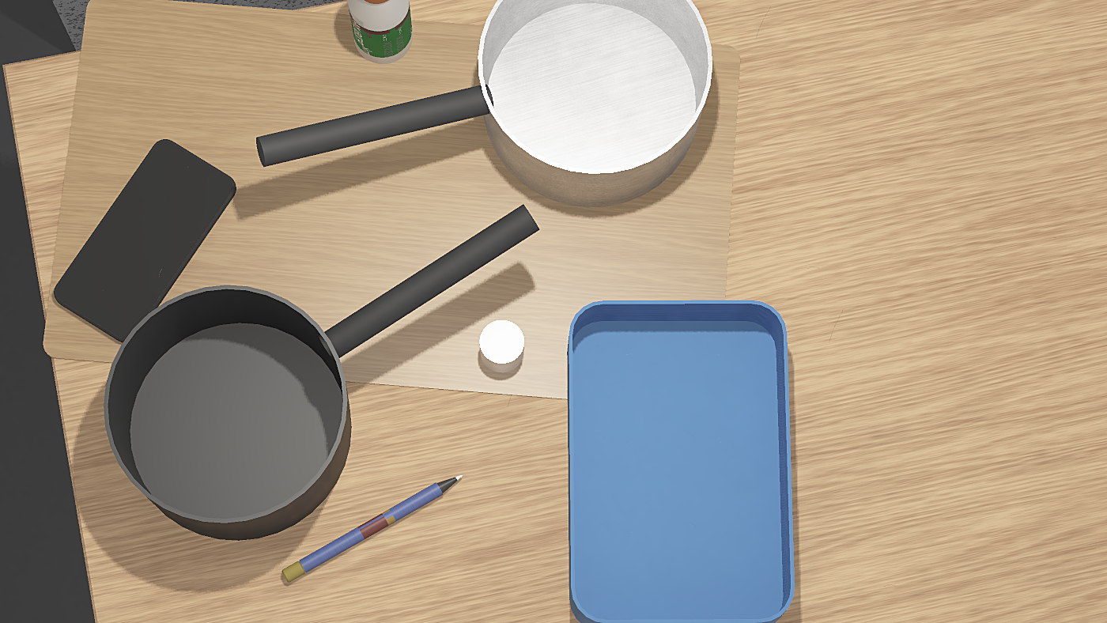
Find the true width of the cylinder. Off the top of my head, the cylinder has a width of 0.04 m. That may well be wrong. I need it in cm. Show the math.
Distance ~ 187.4 cm
Endpoints: (480, 346), (523, 346)
Span in pixels = 523 - 480 = 43 px
Focal length ~ 2570 px
Real span = distance * span in pixels / focal length = 187.4 * 43 / 2570 = 3.1 cm
